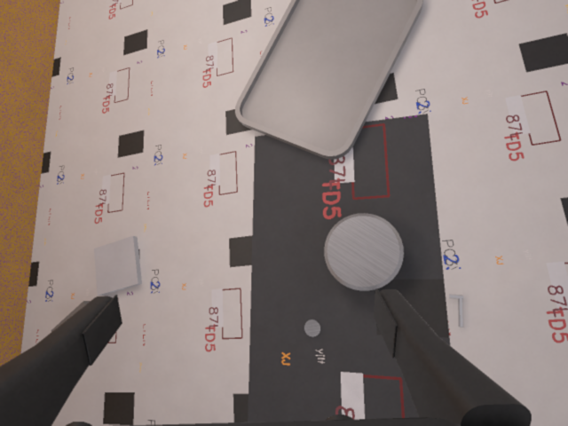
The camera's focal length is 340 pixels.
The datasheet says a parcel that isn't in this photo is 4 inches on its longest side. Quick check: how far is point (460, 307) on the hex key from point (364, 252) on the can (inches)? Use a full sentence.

A straight line from point (460, 307) on the hex key to point (364, 252) on the can would be 4.5 inches long.

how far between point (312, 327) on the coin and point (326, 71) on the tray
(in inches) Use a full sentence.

The vector from point (312, 327) on the coin to point (326, 71) on the tray has a length of 13.2 inches.

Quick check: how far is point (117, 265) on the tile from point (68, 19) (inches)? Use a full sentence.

Going straight from point (117, 265) on the tile to point (68, 19) covers 19.9 inches.

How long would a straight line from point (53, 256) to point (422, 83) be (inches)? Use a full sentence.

Point (53, 256) and point (422, 83) are 23.4 inches apart.

